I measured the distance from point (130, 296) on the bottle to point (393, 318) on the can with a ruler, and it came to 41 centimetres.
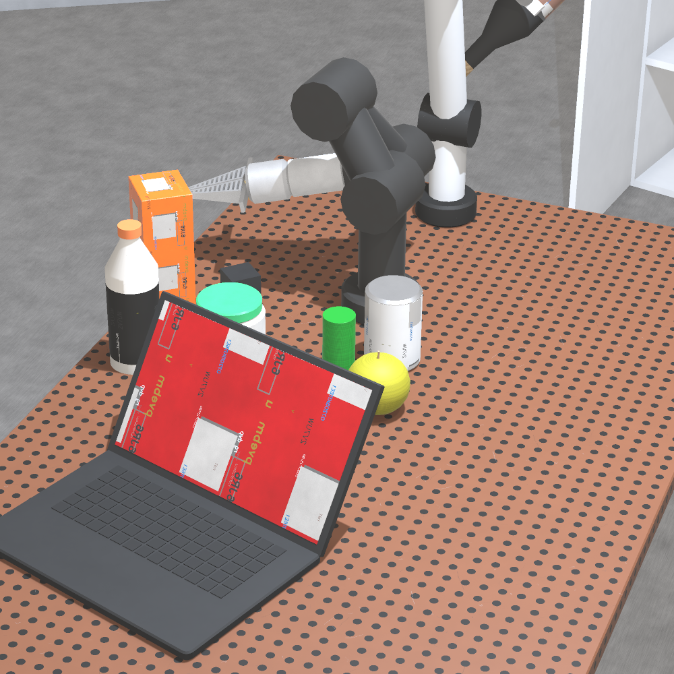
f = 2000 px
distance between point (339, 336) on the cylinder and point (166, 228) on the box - 33 centimetres
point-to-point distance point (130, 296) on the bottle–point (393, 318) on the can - 41 centimetres
